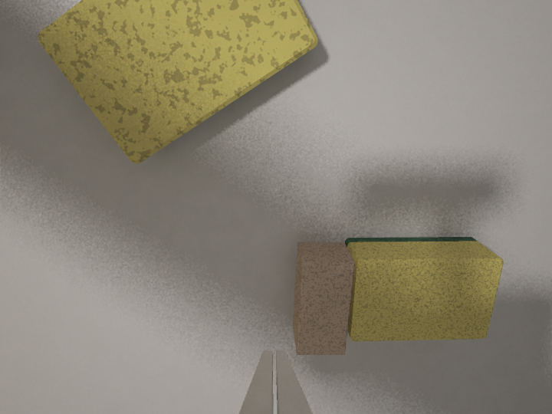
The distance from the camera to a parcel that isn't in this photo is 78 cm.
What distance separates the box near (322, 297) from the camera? Approx. 21.9 cm
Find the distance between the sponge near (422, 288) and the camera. Approx. 21.5 cm
